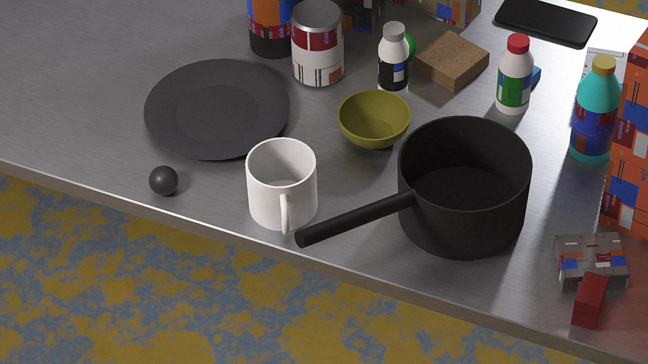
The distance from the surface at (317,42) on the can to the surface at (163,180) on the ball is 29 cm.
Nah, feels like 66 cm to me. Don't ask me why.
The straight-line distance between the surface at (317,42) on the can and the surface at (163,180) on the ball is 29 cm.
